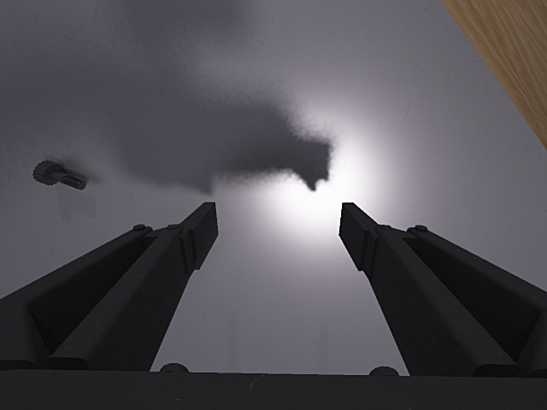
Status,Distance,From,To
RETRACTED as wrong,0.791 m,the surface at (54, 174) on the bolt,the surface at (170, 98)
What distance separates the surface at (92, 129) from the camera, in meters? 0.178
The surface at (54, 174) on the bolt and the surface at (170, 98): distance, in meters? 0.111
